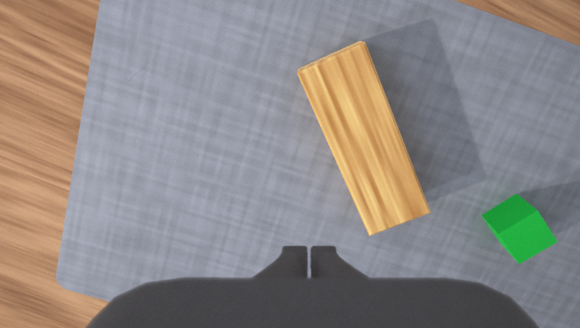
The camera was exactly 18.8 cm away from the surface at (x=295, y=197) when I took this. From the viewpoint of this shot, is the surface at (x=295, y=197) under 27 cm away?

yes

